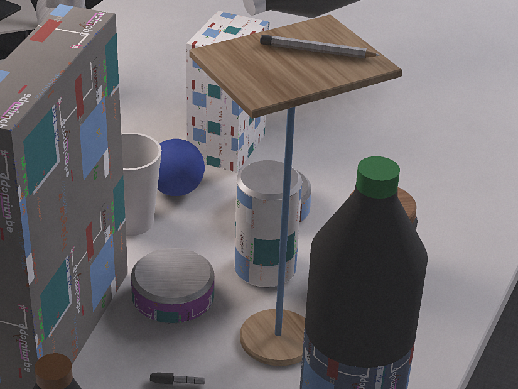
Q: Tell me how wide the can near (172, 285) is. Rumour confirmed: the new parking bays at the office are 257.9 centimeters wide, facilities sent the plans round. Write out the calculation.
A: Distance from the camera ~ 108.9 cm
Opposite edges: (131, 285), (214, 285)
Apparent span = 214 - 131 = 83 px
Focal length ~ 1080 px
Physical span = distance from the camera * apparent span / focal length = 108.9 * 83 / 1080 = 8.4 cm
